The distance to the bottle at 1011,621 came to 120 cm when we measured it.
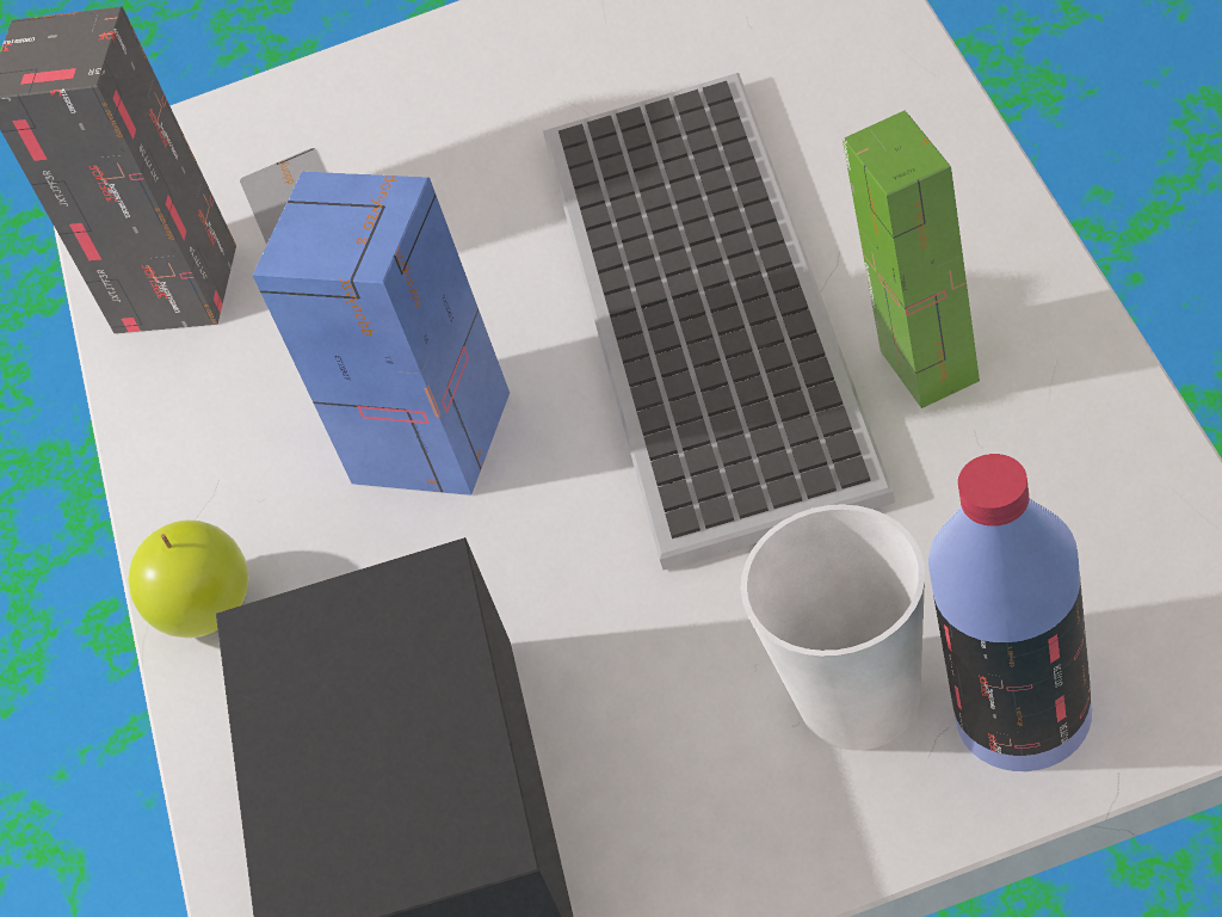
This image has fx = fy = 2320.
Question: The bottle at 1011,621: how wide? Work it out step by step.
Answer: Depth = 120.0 cm (as stated)
Endpoints: (938, 622), (1082, 602)
Size in pixels = sqrt((1082 - 938)**2 + (622 - 602)**2) = 145 px
Real size = depth * size in pixels / focal length = 120.0 * 145 / 2320 = 7.5 cm
